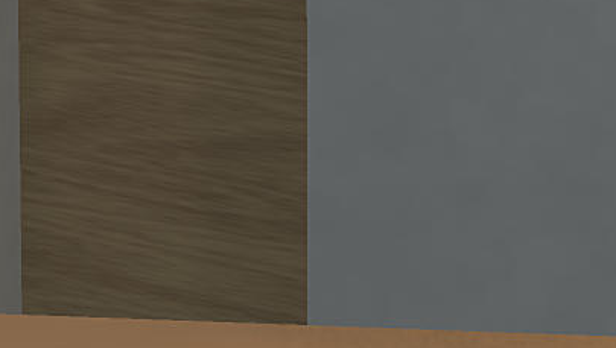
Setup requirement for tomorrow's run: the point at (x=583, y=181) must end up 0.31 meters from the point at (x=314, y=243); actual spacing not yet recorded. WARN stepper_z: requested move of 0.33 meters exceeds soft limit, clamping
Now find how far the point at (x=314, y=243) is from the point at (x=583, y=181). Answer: 0.22 meters
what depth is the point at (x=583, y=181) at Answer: 3.13 meters
